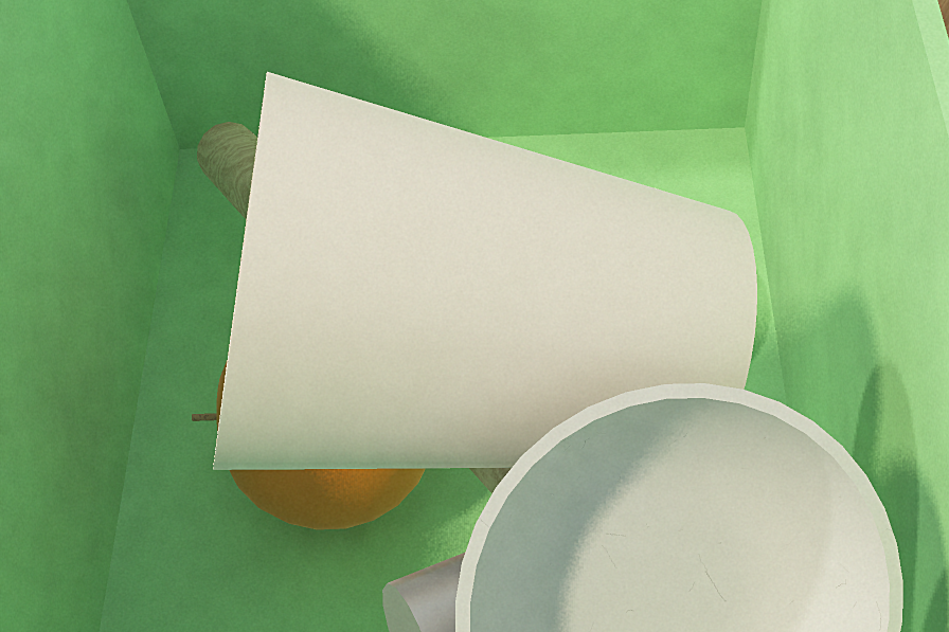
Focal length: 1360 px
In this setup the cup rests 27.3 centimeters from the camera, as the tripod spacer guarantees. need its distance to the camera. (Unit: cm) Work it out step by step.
Distance = 27.3 cm (your figure)
There's nothing to calculate: the depth is 27.3 cm.
